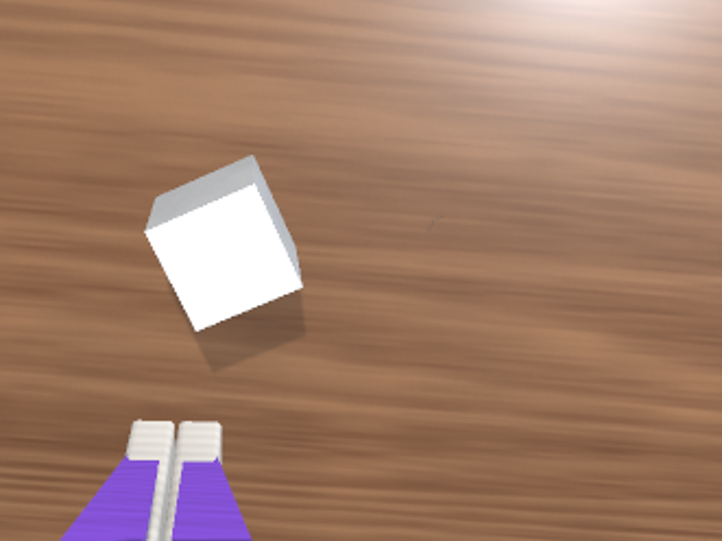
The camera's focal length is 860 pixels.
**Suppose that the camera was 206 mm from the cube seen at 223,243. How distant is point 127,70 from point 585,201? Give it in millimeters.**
Around 129 mm

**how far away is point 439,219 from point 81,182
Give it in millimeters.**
Around 98 mm

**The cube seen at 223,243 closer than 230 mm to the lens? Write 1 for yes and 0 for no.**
1

